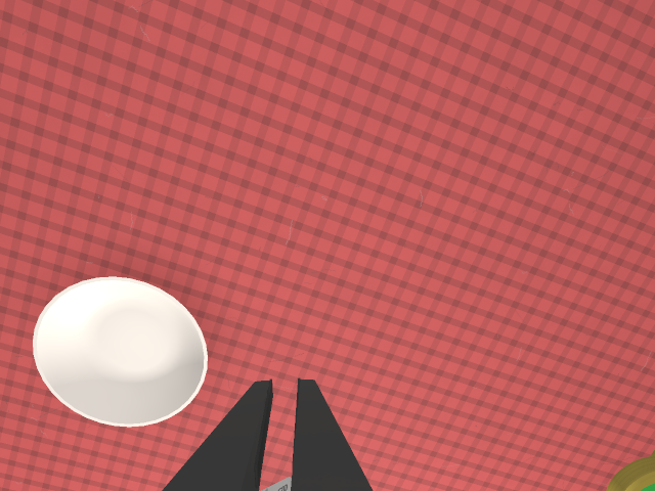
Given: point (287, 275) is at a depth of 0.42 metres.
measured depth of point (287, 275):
0.42 metres
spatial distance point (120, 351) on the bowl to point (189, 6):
0.33 metres
